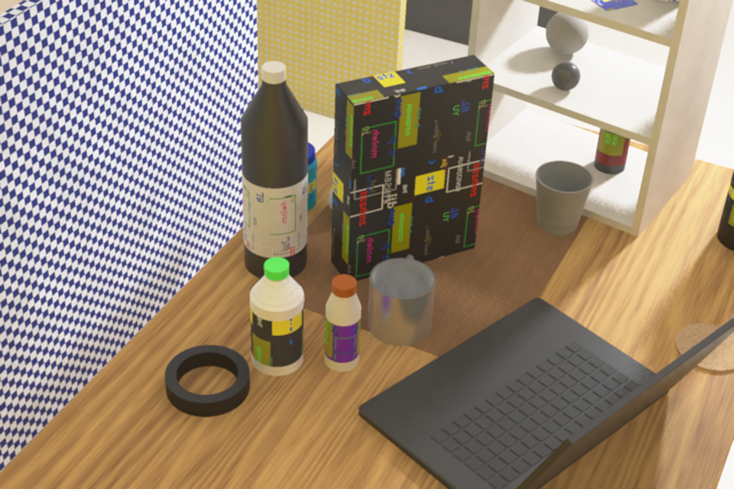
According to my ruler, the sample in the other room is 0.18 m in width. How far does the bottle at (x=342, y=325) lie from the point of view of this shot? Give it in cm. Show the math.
Actual size ≈ 4.3 cm
Opposite edges: (326, 322), (360, 322)
Size in the image = 360 - 326 = 34 px
Focal length ≈ 1220 px
Depth = focal length · actual size / size in the image = 1220 · 4.3 / 34 = 154.3 cm
